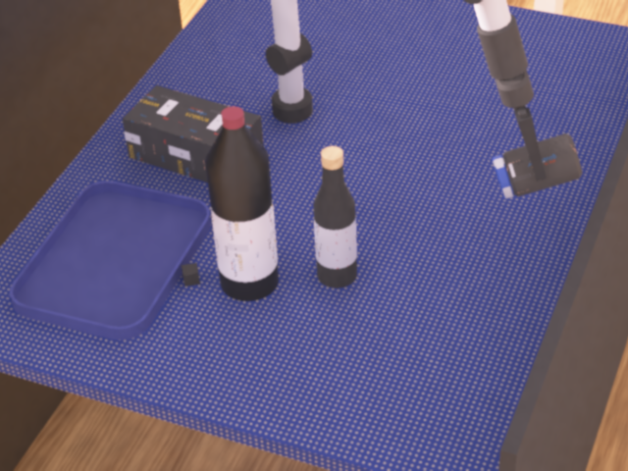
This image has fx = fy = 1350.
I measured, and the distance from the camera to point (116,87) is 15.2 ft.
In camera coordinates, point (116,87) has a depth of 15.2 ft.
